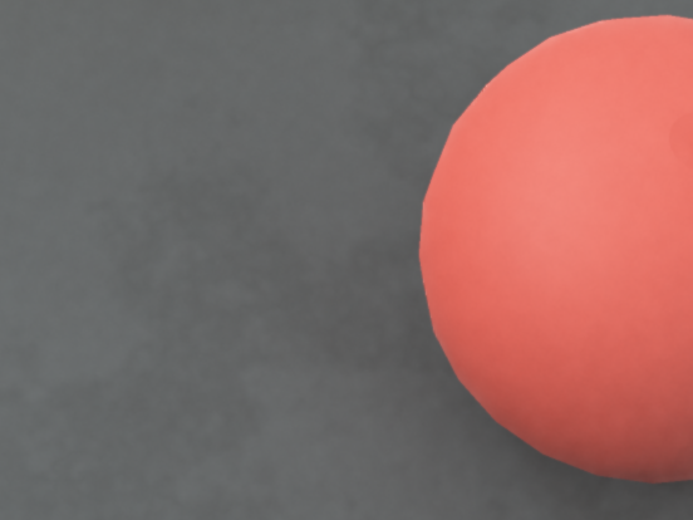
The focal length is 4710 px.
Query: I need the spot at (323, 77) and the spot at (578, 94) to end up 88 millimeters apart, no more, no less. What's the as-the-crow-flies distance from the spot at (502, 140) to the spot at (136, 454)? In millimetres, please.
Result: About 71 millimeters apart.
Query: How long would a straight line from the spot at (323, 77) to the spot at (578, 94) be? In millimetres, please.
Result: About 70 millimeters.
